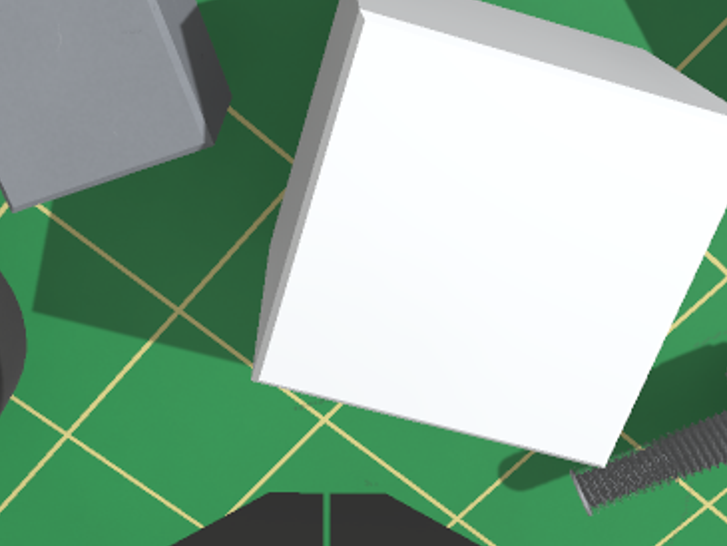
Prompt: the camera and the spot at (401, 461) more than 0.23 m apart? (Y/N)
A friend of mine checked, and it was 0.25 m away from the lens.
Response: Y

